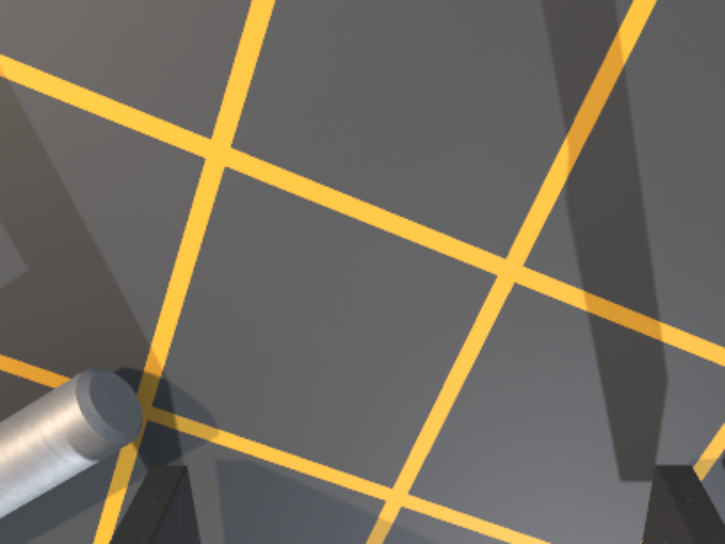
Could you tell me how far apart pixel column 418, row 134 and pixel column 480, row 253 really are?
~19 millimeters.
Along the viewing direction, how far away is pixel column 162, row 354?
~115 millimeters.
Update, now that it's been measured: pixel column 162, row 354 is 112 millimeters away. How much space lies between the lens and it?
112 millimeters.
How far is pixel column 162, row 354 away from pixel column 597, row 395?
~68 millimeters.
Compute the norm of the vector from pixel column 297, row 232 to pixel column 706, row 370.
~65 millimeters.
